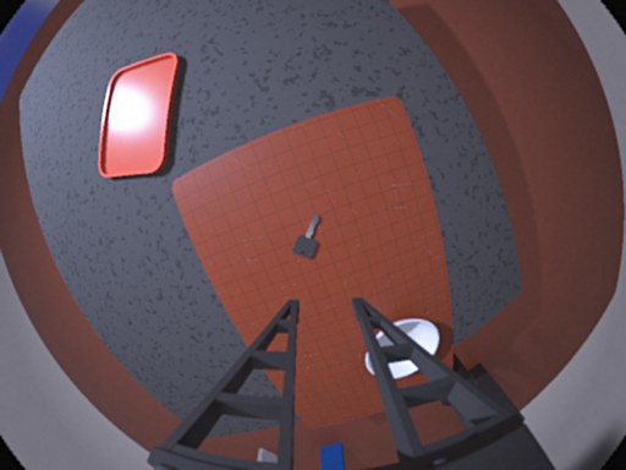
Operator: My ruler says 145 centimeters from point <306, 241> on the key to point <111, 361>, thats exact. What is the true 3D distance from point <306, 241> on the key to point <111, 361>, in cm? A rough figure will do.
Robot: 145
